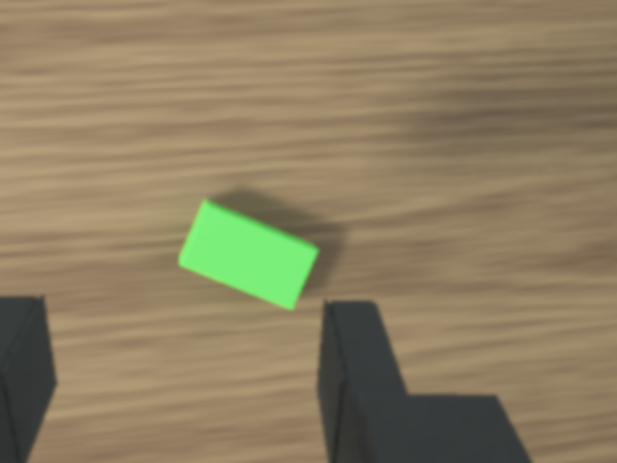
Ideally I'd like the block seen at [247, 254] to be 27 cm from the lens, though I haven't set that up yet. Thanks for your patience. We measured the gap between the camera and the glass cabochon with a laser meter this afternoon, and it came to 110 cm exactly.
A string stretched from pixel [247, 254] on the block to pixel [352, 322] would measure 9 cm.
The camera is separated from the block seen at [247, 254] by 19.2 cm.
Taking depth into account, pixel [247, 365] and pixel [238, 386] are 0.8 cm apart.
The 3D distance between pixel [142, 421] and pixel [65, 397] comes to 2.8 cm.
